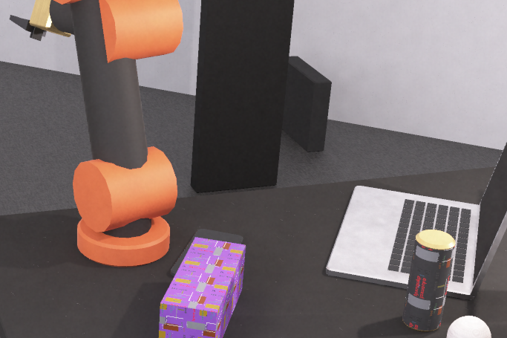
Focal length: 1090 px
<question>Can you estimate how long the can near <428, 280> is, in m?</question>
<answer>0.14 m</answer>
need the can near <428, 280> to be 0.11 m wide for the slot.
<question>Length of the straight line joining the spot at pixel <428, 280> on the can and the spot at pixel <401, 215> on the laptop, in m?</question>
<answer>0.35 m</answer>
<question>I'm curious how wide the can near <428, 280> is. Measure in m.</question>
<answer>0.05 m</answer>
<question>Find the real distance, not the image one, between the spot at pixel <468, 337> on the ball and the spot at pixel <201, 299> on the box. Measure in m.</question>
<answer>0.35 m</answer>
